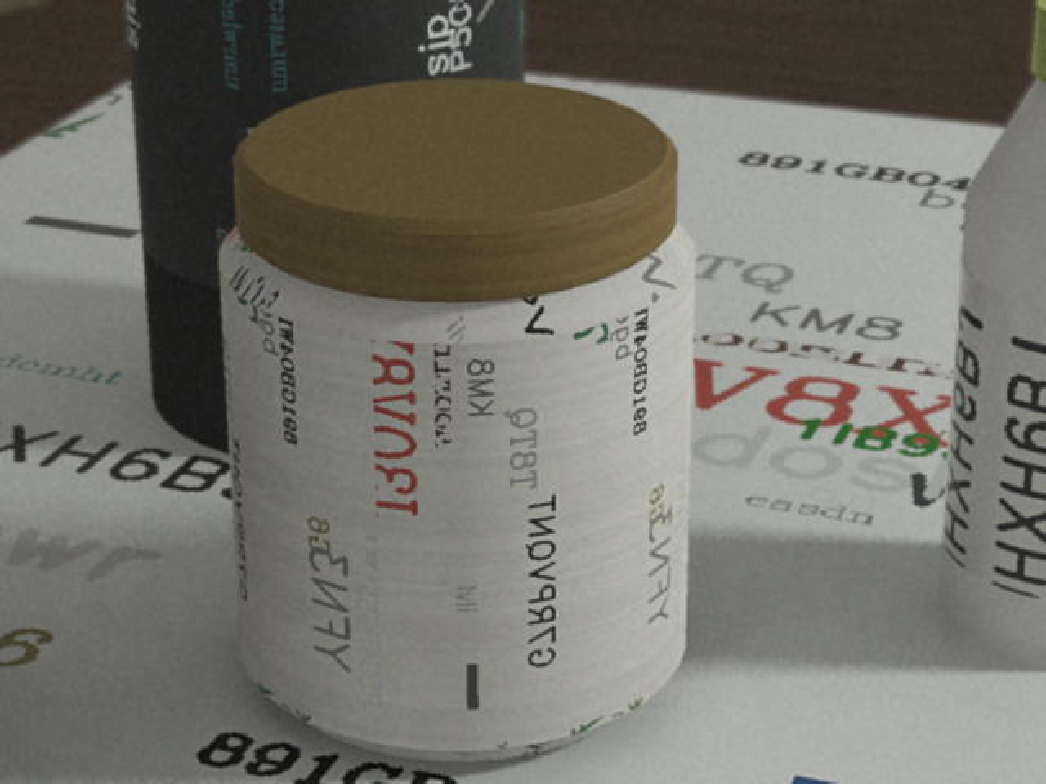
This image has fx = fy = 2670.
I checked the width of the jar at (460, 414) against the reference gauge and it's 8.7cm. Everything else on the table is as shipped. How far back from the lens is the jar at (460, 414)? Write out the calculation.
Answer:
Actual span = 8.7 cm (your figure)
Edge pixels: (227, 419), (690, 419)
Span in pixels = 690 − 227 = 463 px
Distance from the camera = focal length × actual span ÷ span in pixels = 2670 × 8.7 ÷ 463 = 50.2 cm
